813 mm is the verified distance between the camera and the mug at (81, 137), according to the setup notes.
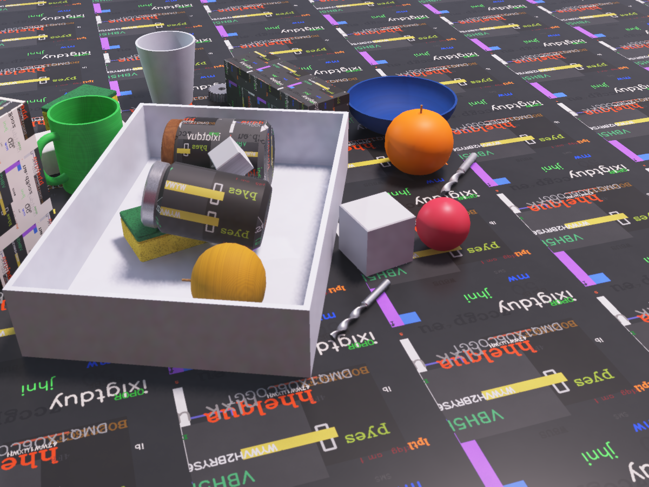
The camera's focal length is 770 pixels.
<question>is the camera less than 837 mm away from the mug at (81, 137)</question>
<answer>Yes.</answer>
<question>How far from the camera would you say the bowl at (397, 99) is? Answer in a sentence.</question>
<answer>Measured from the camera, the bowl at (397, 99) is 1035 mm away.</answer>
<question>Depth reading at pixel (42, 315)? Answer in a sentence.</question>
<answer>The distance from the camera to pixel (42, 315) is 614 mm.</answer>
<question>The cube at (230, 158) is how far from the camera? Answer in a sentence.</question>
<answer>The cube at (230, 158) is at a depth of 760 mm.</answer>
